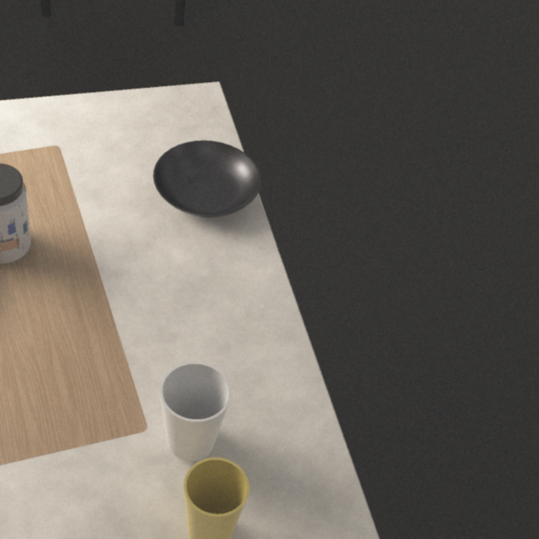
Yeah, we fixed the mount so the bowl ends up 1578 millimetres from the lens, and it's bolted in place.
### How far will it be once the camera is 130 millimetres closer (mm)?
1448 millimetres

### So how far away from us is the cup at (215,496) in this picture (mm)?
approximately 1186 millimetres

